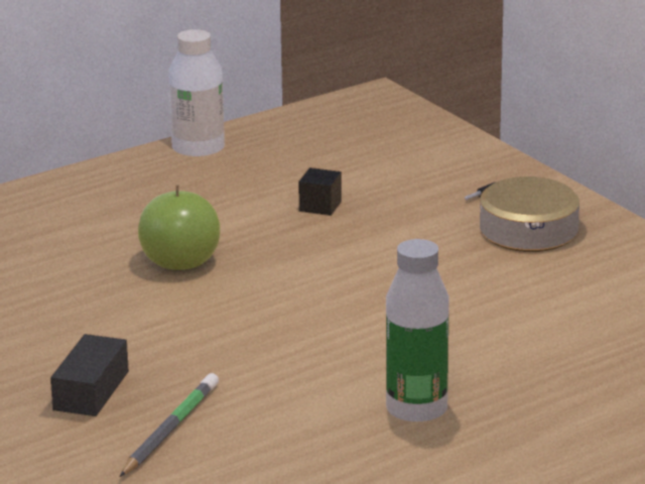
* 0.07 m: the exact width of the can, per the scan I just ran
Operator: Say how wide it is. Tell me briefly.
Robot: Using the given value, 0.07 m.
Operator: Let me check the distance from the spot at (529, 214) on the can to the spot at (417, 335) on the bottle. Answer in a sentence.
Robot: It comes to 0.25 m.
